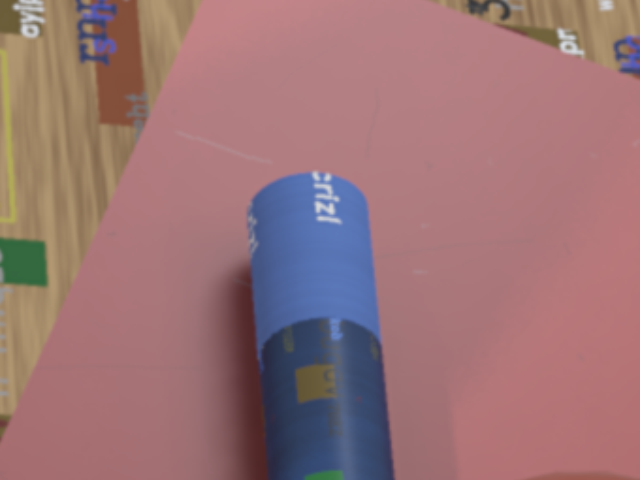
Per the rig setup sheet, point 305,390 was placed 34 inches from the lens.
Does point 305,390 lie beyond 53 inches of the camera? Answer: no
